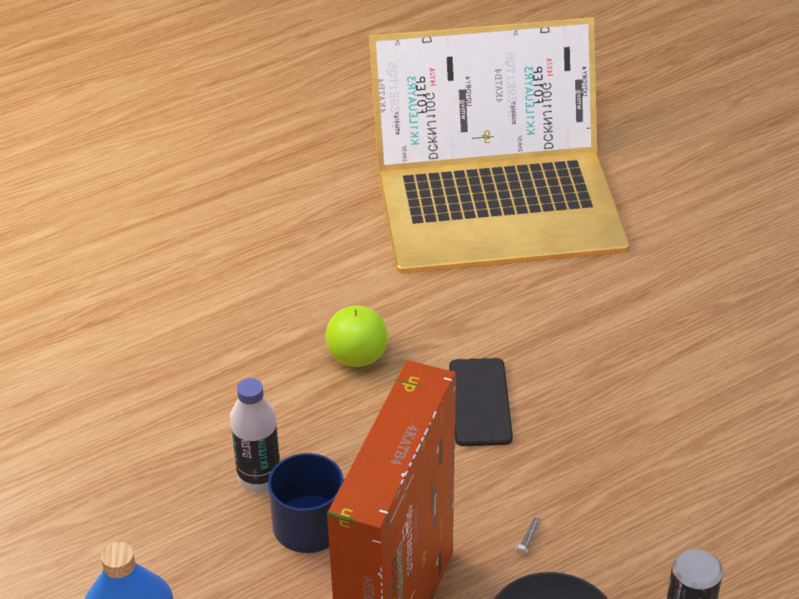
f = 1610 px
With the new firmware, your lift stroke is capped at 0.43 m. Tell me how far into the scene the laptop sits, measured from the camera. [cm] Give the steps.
True span ≈ 33.0 cm
Edge pixels: (377, 155), (596, 134)
Apparent span = √((596 − 377)² + (155 − 134)²) = 220 px
Depth = focal length × true span ÷ apparent span = 1610 × 33.0 ÷ 220 = 241.5 cm
